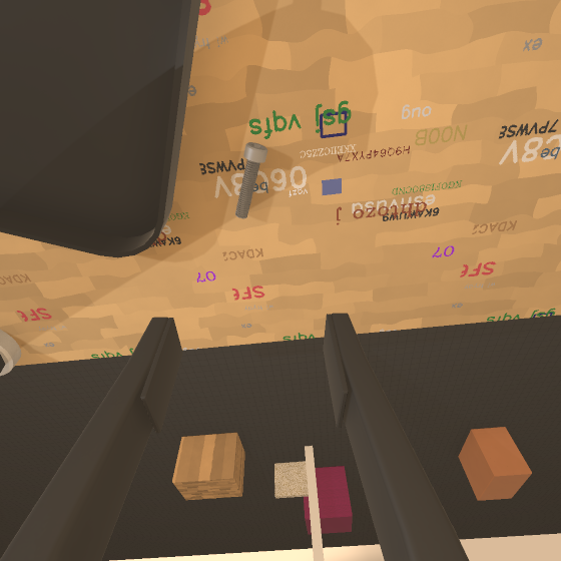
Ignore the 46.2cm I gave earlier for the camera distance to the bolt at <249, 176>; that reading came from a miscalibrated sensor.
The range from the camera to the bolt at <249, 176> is 27.9cm.
